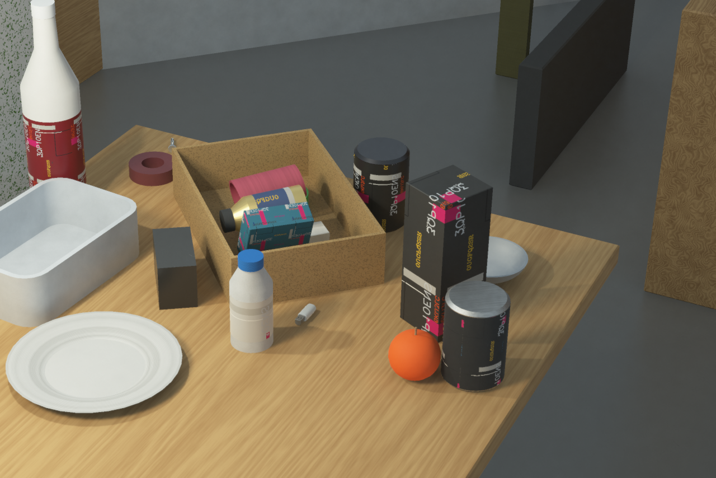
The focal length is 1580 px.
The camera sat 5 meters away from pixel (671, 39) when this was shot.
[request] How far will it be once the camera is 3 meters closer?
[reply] Going by the figure you gave, it's 2 meters.
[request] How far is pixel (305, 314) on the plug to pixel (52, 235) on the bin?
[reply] 0.38 meters
